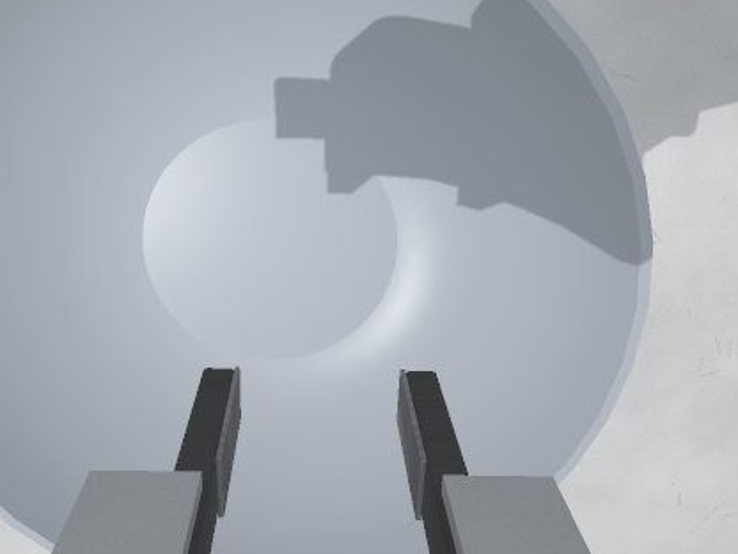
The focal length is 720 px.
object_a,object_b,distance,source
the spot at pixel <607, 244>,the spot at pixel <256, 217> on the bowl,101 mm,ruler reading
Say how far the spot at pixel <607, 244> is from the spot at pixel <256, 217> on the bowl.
101 mm.
